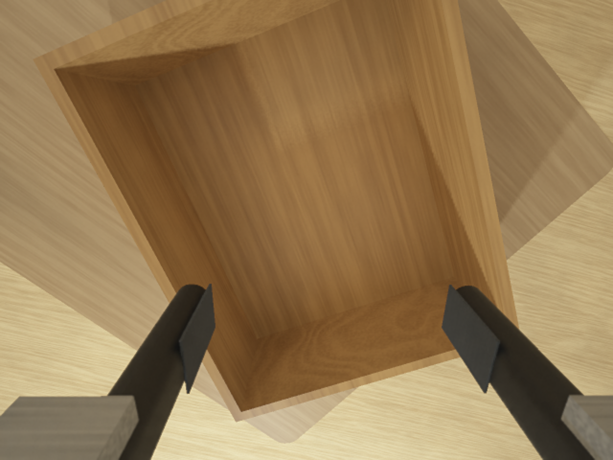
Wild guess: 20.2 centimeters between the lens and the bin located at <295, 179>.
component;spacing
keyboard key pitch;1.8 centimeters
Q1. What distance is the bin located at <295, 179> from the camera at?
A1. 27.2 centimeters

